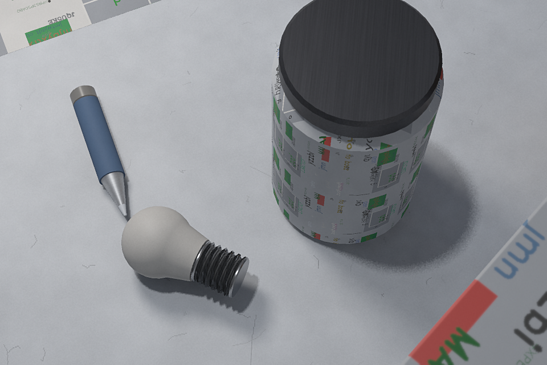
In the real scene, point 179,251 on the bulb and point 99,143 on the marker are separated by 9.8 cm, point to point.
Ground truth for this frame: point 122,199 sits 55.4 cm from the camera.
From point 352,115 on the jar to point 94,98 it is 20.3 cm.
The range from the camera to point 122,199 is 55.4 cm.
